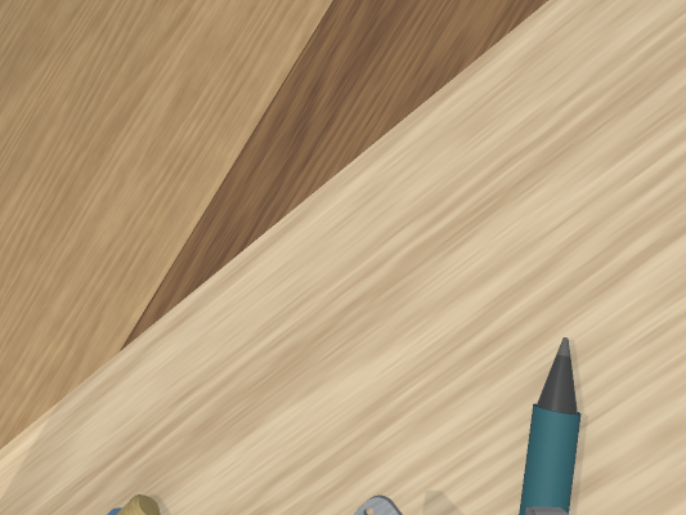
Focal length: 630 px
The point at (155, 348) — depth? ~275 mm
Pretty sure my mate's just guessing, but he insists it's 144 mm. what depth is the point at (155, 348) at ~275 mm
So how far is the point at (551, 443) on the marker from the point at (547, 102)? ~122 mm
